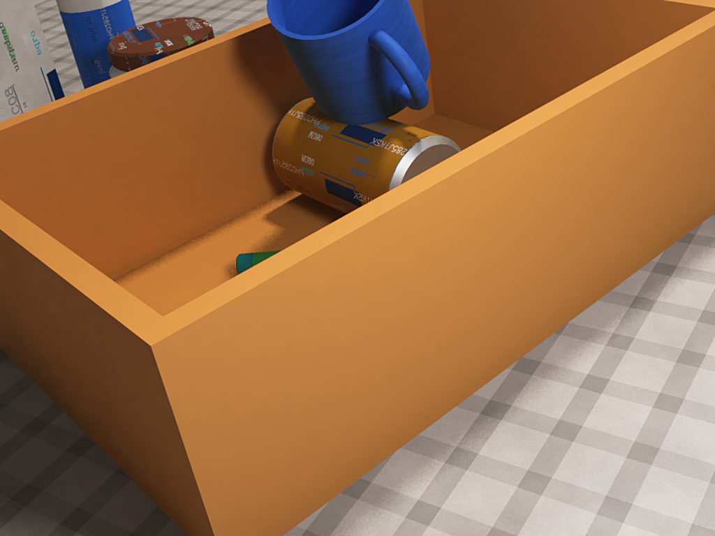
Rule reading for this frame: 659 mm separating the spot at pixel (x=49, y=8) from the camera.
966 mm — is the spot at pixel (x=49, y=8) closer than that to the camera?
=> yep
